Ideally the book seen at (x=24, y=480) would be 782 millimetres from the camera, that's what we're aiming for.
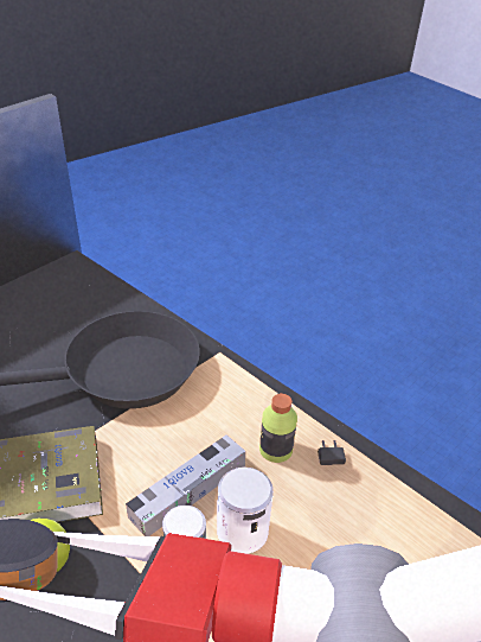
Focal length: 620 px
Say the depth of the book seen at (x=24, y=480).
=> 889 millimetres
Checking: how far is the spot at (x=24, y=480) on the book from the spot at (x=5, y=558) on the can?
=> 421 millimetres
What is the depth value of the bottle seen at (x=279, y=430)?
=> 926 millimetres
